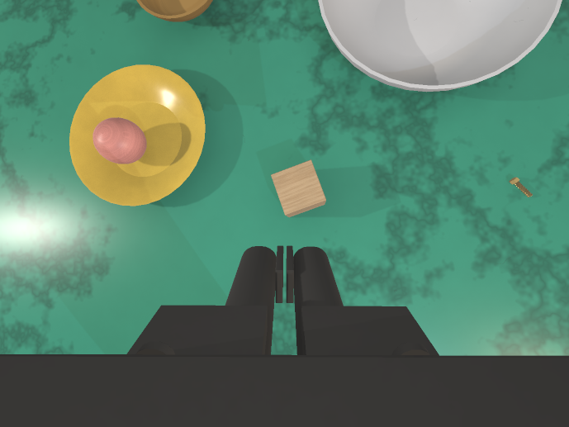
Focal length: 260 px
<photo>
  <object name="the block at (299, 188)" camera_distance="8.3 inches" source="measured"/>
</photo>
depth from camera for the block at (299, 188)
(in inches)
The depth is 8.3 inches.
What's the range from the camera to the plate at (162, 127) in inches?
10.4 inches.
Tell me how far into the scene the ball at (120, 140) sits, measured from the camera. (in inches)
The depth is 8.9 inches.
